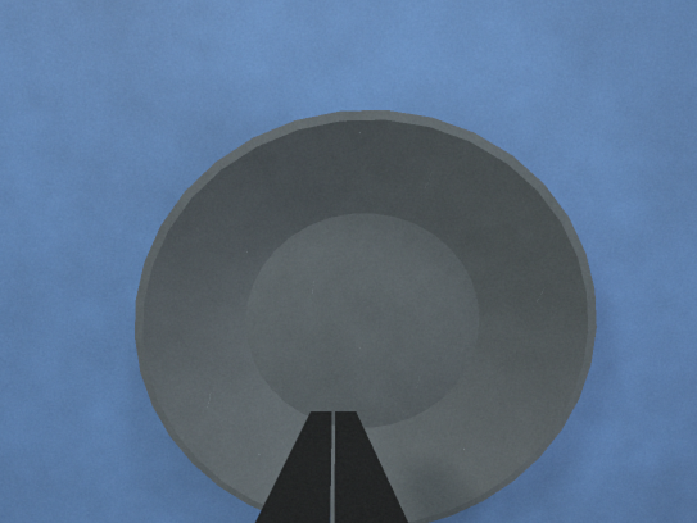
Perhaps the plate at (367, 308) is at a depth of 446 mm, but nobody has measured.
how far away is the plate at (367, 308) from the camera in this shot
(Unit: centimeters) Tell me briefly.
Close to 19.2cm.
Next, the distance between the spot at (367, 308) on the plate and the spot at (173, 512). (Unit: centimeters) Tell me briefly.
13.9cm or so.
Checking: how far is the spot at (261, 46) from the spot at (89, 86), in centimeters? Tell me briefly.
~6.4cm
